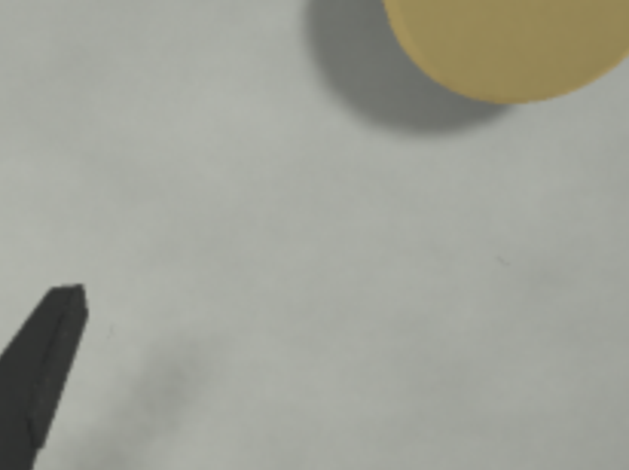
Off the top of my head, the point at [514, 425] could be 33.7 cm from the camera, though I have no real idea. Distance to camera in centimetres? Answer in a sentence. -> Relative to the camera, the point at [514, 425] sits at a depth of 38.6 cm.
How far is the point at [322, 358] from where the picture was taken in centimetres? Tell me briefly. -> The camera depth at the point at [322, 358] is 36.2 cm.
